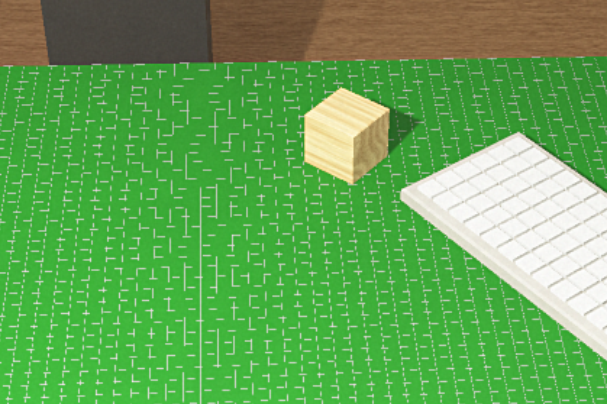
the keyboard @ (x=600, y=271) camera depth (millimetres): 1137
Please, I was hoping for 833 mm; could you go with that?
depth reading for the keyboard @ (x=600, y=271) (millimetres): 1137
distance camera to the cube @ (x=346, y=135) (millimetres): 1196
